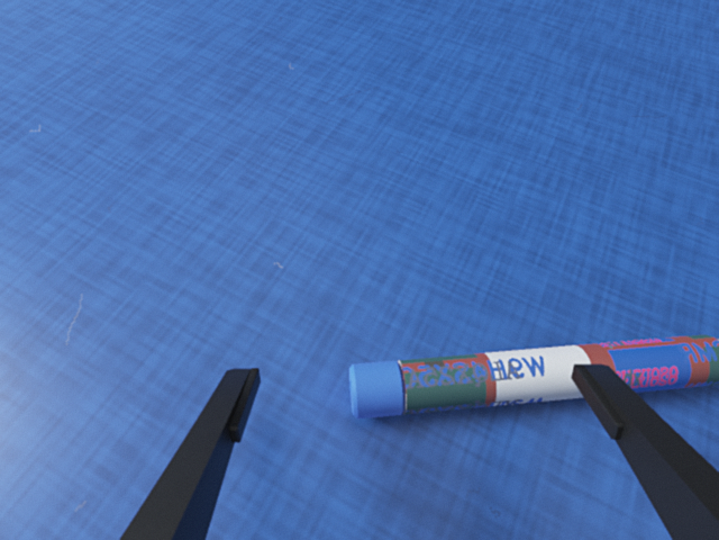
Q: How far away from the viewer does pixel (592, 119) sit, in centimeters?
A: about 19.4 cm
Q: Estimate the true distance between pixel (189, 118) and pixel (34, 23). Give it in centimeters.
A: about 10.8 cm
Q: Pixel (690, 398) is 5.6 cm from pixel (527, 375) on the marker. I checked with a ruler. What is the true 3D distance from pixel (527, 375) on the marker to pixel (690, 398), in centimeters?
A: 5.6 cm
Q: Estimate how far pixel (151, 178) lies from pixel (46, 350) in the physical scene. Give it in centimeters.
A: about 7 cm
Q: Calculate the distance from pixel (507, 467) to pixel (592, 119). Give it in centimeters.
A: about 15.3 cm
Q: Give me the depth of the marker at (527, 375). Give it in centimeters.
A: about 11.8 cm
